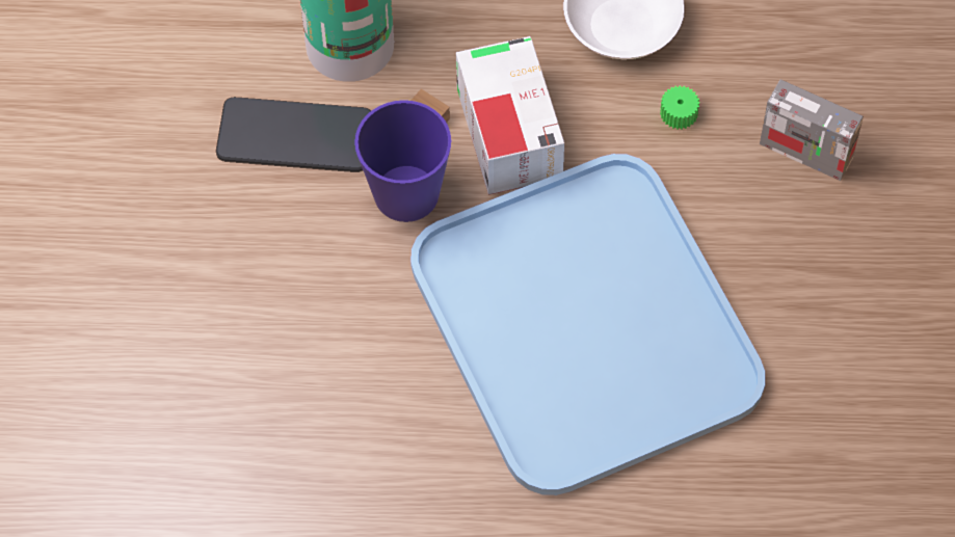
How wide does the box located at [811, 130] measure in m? 0.09 metres
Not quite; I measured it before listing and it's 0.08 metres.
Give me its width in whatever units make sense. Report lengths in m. 0.08 metres
